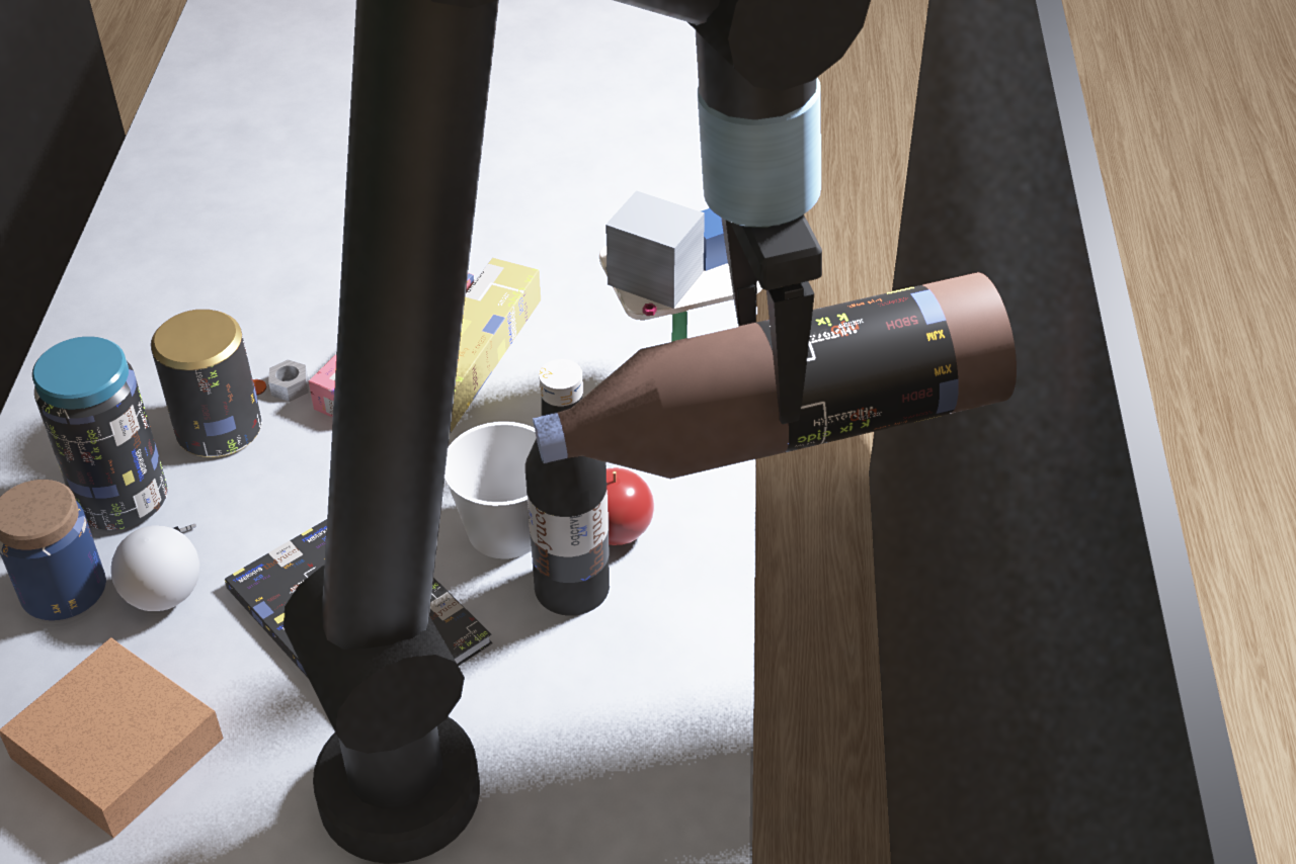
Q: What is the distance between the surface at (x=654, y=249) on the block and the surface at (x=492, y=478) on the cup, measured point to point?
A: ~23.6 cm.
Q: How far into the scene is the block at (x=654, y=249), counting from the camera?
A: ~132.7 cm.
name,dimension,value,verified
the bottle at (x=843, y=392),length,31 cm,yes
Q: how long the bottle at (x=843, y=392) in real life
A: 31 cm.
